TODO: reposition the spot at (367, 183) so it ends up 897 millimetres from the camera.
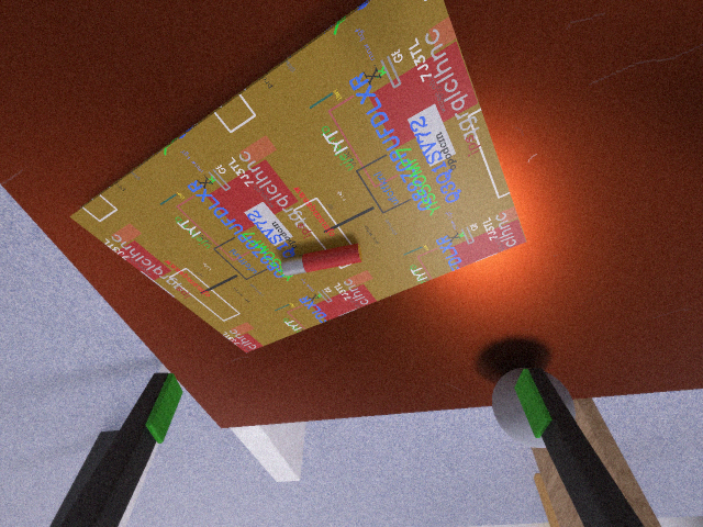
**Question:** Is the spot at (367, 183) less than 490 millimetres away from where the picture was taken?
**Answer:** Yes

